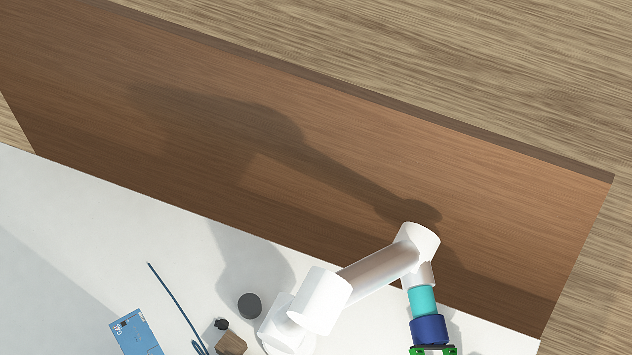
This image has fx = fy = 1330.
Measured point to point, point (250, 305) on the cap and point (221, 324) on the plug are 0.07 m apart.
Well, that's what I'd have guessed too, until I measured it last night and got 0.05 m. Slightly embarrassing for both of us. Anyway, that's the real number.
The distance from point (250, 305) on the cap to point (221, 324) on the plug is 0.05 m.
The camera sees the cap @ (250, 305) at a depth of 1.93 m.
